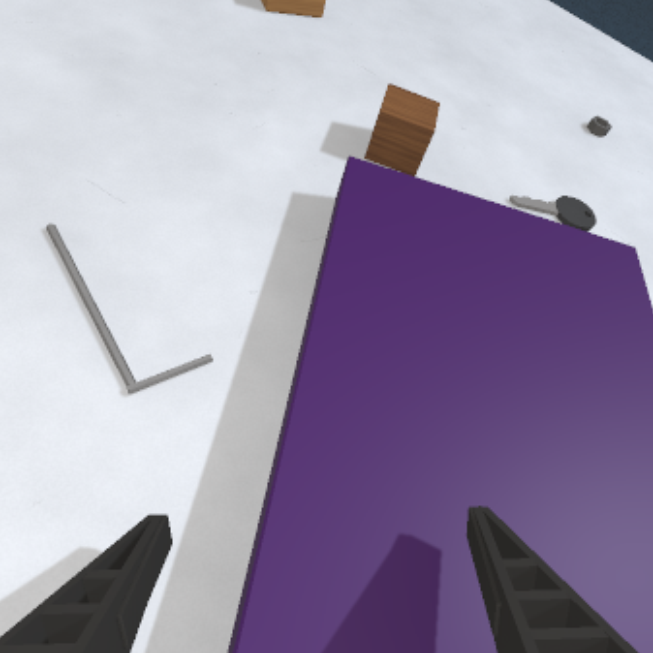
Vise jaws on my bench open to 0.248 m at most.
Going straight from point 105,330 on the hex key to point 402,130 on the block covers 0.16 m.
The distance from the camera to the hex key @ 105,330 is 0.181 m.
